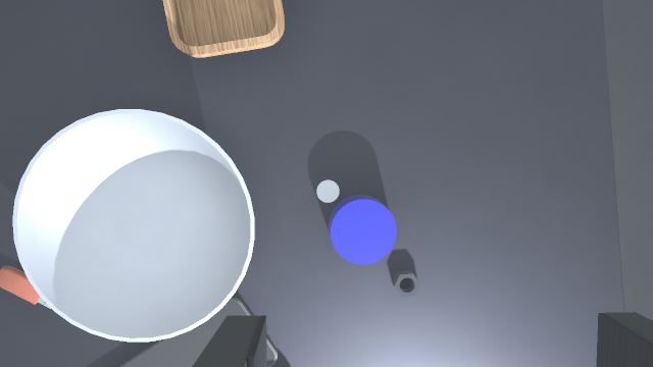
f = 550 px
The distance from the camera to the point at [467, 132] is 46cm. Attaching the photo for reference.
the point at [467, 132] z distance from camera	46cm
